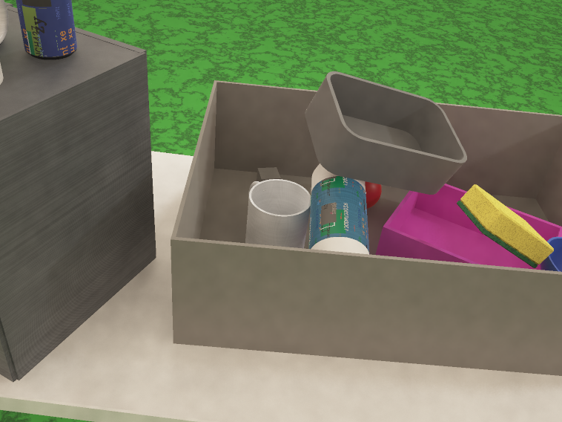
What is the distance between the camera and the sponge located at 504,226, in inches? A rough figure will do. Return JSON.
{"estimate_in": 27}
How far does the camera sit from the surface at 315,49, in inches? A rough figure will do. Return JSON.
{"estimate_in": 129}
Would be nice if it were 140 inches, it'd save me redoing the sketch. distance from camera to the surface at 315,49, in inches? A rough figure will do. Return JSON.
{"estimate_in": 129}
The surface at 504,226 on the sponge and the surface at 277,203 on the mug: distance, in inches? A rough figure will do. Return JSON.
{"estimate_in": 13}
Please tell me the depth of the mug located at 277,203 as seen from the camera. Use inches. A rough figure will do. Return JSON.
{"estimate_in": 33}
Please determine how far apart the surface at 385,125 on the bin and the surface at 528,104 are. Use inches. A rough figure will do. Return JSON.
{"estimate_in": 94}
